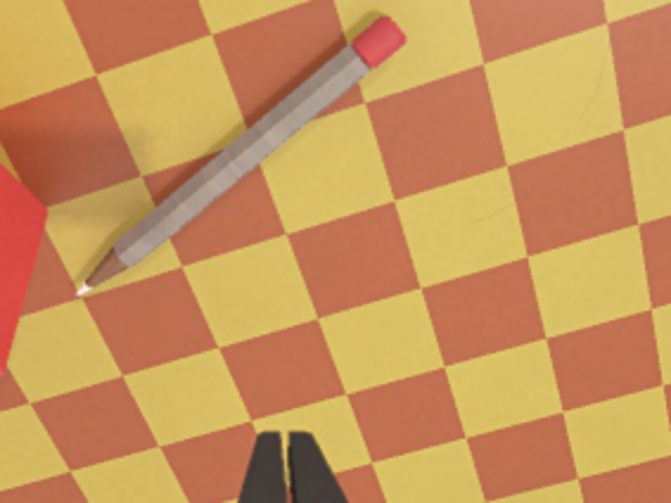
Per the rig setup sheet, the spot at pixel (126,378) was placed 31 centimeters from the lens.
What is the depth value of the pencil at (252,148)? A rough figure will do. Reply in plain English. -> The z-distance from the camera to the pencil at (252,148) is 26 centimeters.
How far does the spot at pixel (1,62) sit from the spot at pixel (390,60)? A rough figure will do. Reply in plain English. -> In the real scene, the spot at pixel (390,60) and the spot at pixel (1,62) are separated by 11 centimeters, point to point.
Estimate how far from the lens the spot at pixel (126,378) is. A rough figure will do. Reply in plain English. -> In camera coordinates, the spot at pixel (126,378) has a depth of 31 centimeters.
